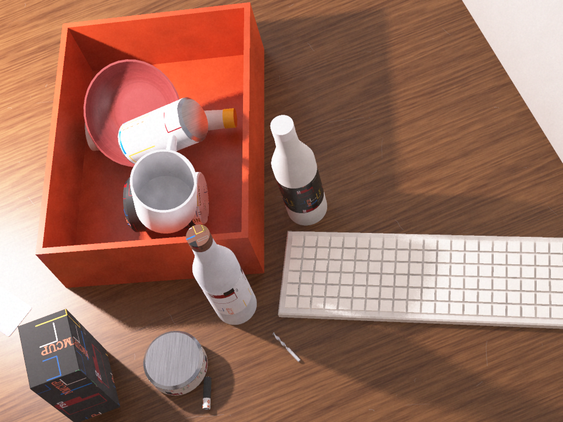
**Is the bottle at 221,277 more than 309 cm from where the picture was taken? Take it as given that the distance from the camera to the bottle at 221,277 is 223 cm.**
nope

